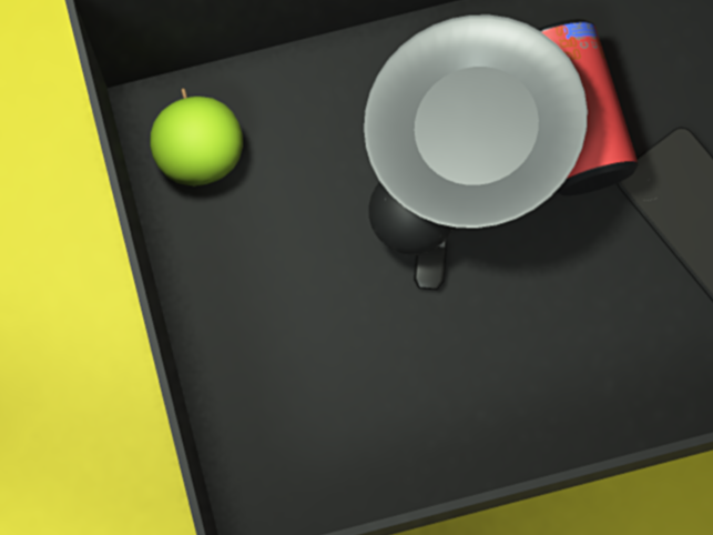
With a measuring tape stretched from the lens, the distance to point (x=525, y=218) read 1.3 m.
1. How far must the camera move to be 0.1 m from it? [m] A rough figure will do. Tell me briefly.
That would be 1.2 m.
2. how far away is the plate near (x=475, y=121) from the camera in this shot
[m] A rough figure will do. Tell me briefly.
The depth is 1.2 m.
